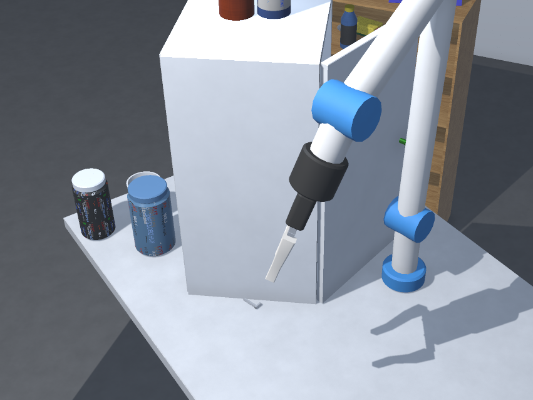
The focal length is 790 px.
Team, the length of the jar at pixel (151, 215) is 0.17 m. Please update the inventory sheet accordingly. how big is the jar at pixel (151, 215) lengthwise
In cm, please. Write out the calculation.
Real size = 17.0 cm (given)
There's nothing to calculate: the length is 17.0 cm.
